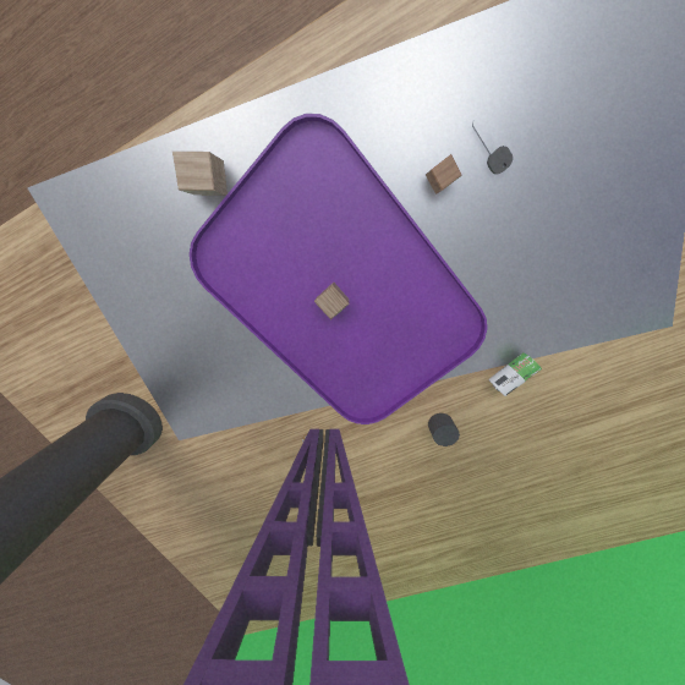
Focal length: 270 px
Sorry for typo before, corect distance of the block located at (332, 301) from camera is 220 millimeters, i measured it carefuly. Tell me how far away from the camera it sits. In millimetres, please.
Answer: The depth is 220 millimeters.
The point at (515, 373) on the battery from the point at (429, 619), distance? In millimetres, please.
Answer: It comes to 356 millimeters.
